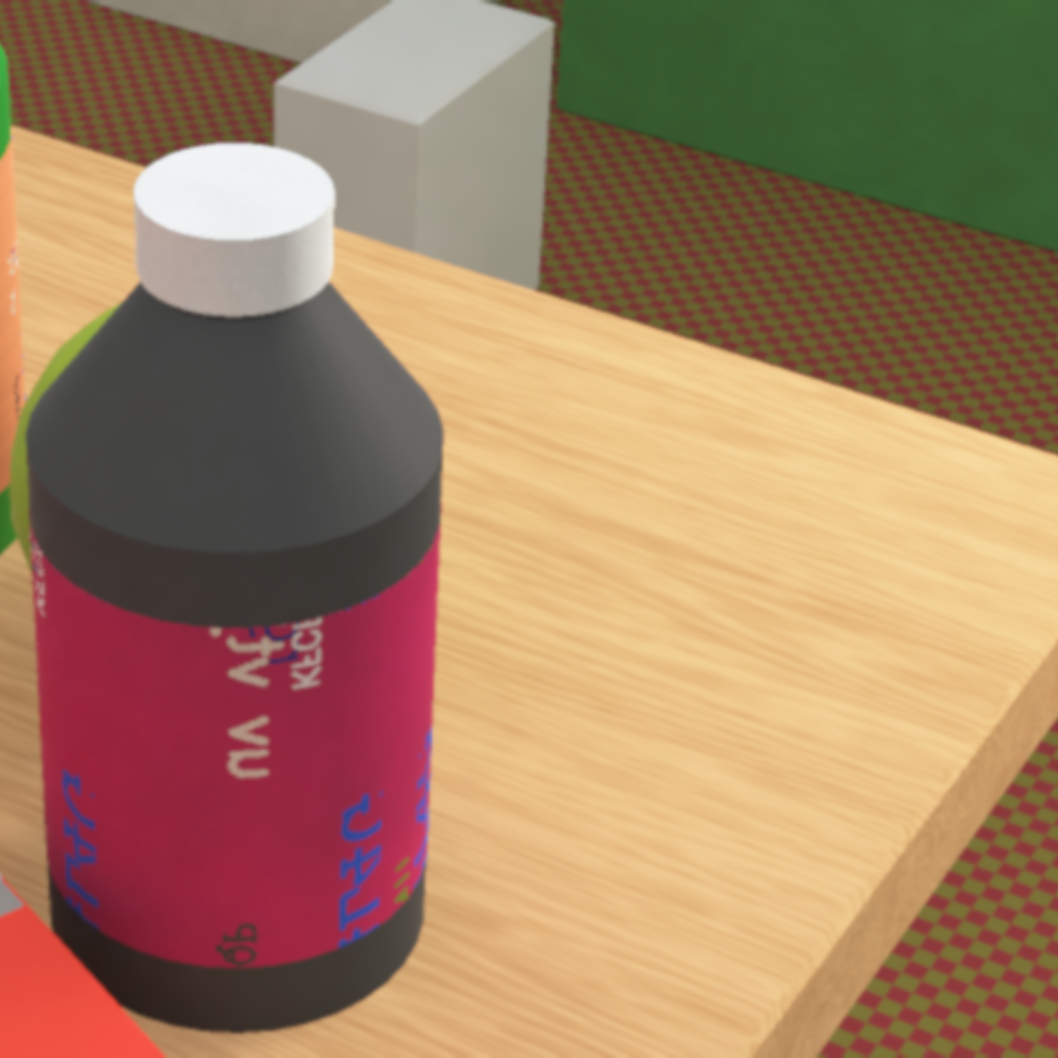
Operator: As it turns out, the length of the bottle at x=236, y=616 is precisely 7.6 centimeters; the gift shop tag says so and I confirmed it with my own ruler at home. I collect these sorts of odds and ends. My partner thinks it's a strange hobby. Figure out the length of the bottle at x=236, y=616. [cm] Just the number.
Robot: 7.6
